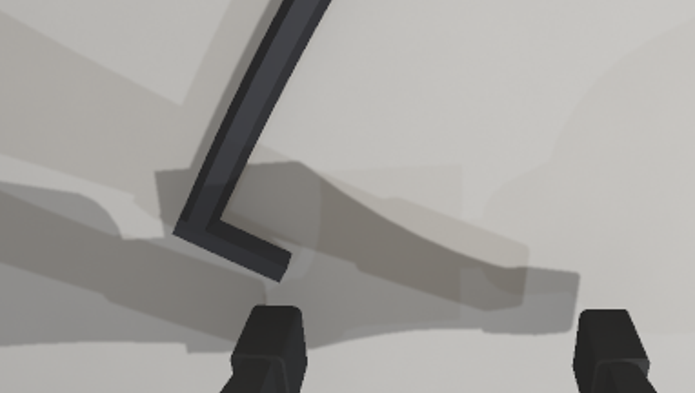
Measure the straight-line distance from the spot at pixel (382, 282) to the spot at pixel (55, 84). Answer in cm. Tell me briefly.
Close to 8.3 cm.
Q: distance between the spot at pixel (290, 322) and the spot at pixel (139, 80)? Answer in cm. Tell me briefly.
Looks like 5.8 cm.
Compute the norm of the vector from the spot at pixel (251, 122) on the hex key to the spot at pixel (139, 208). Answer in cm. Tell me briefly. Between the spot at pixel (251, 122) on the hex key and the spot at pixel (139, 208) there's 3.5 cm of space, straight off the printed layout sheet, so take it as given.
3.5 cm
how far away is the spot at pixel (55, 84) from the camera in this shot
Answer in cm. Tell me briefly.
12.8 cm from the camera.
